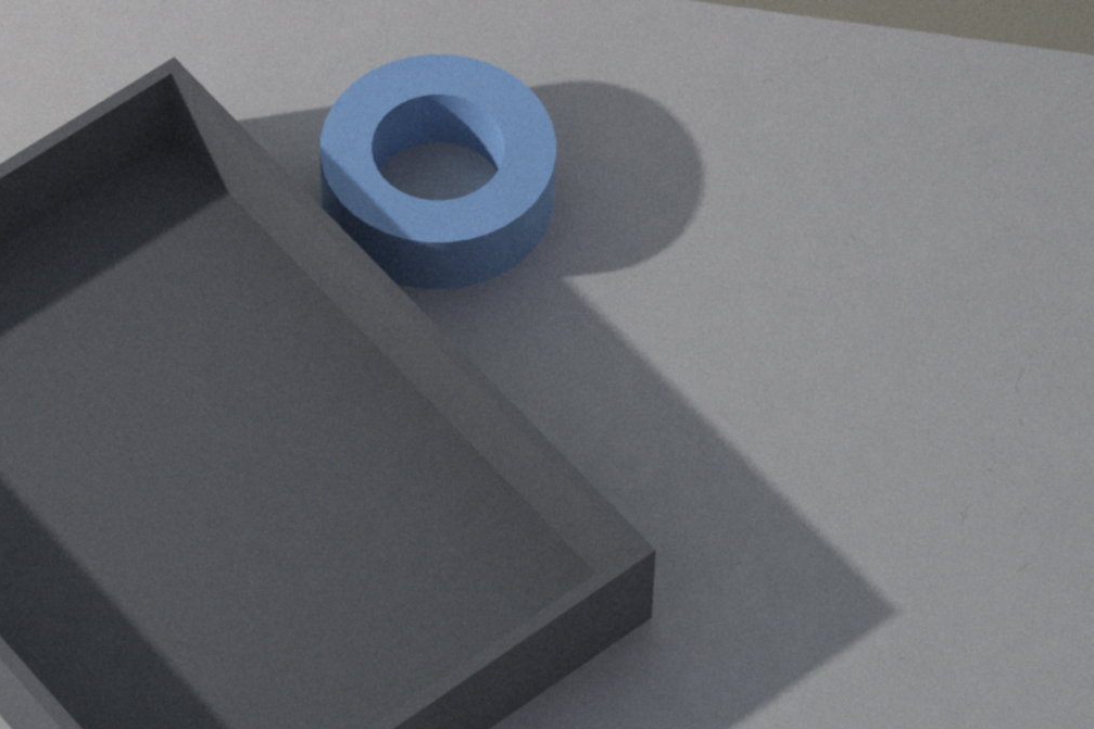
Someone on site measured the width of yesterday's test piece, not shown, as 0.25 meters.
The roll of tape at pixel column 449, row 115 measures 0.06 meters across.
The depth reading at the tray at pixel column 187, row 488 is 1.24 meters.
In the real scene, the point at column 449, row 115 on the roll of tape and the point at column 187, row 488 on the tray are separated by 0.12 meters, point to point.
